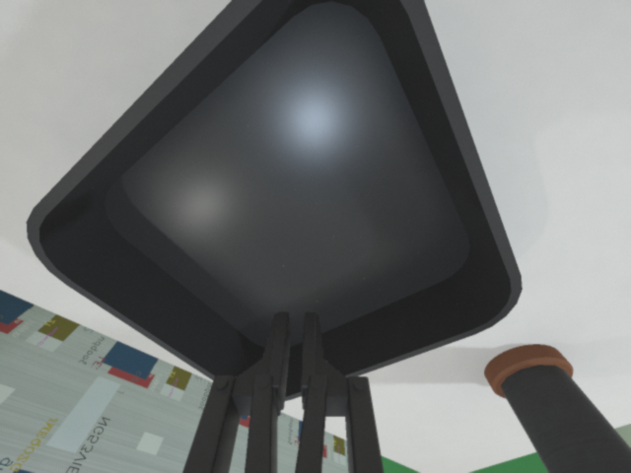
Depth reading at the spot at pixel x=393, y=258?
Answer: approx. 236 millimeters
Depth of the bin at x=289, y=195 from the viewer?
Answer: approx. 206 millimeters
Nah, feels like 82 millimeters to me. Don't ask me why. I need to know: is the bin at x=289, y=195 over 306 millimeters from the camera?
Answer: no
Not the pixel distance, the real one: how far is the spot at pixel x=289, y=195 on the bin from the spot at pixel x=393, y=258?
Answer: approx. 113 millimeters
